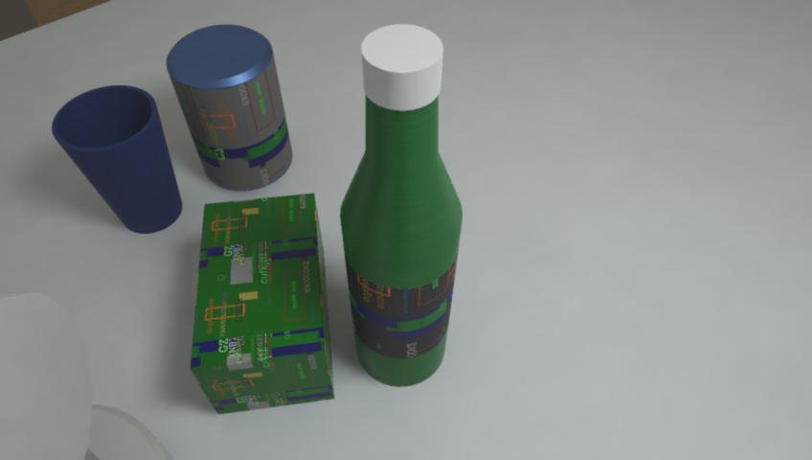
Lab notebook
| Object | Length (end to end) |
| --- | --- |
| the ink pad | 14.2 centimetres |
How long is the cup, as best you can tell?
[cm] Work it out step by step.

Distance ≈ 43.4 cm
Endpoints: (83, 93), (180, 214)
Apparent span = √((180 − 83)² + (214 − 93)²) = 155 px
Focal length ≈ 590 px
Real span = distance × apparent span ÷ focal length = 43.4 × 155 ÷ 590 = 11.4 cm
